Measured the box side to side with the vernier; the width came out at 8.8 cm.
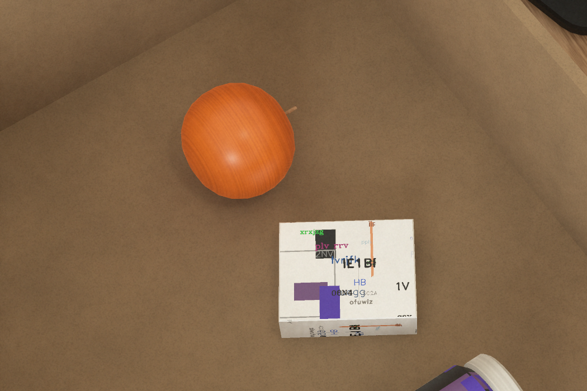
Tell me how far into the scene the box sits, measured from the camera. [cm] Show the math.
True size ~ 8.8 cm, as given
Endpoints: (279, 280), (414, 276)
Size in pixels = sqrt((414 - 279)**2 + (280 - 276)**2) = 135 px
Focal length ~ 1610 px
Distance from the camera = focal length * true size / size in pixels = 1610 * 8.8 / 135 = 104.9 cm
